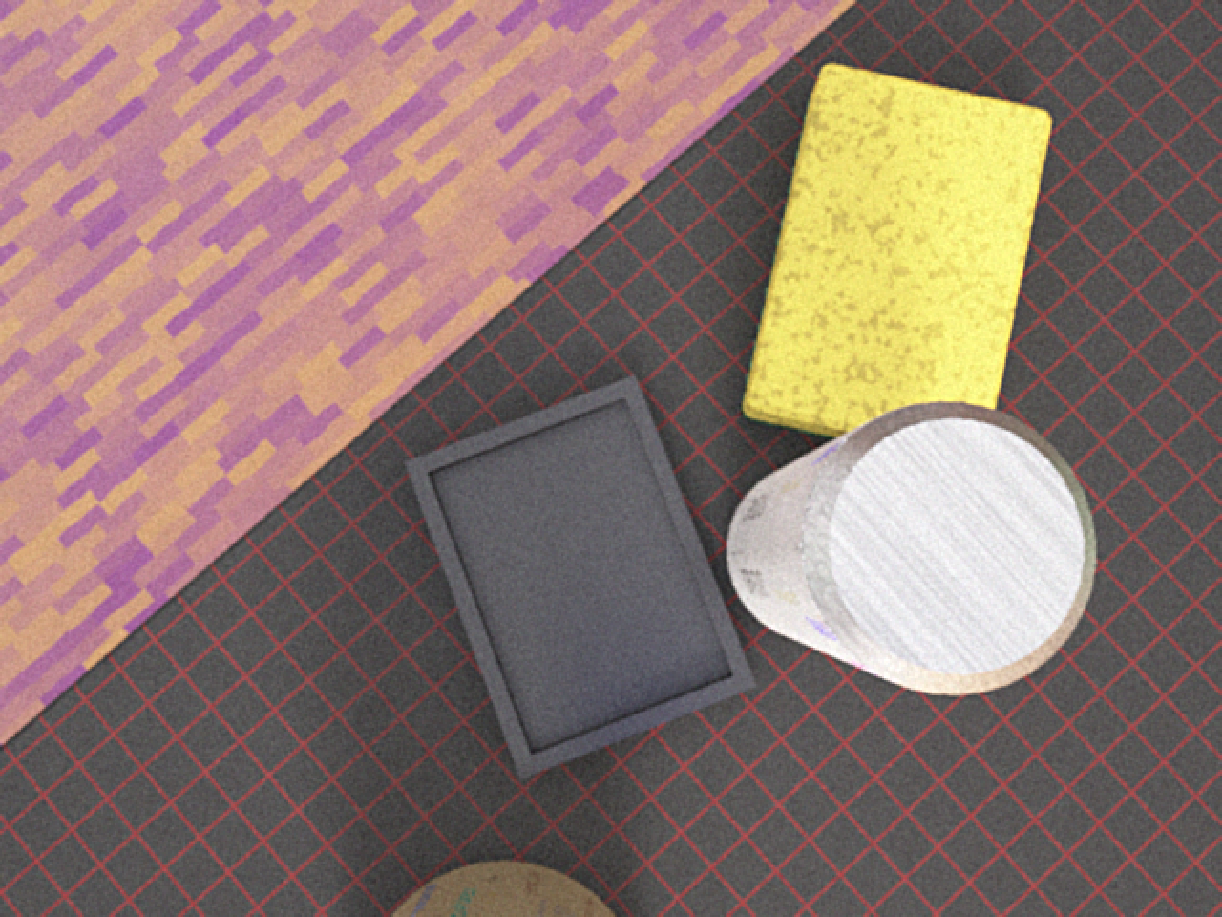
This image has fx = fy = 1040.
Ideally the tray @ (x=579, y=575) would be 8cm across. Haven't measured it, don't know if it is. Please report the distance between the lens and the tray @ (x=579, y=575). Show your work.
True size ≈ 7.3 cm
Endpoints: (463, 620), (694, 530)
Apparent size = sqrt((694 - 463)^2 + (620 - 530)^2) = 248 px
Distance = focal length * true size / apparent size = 1040 * 7.3 / 248 = 30.6 cm
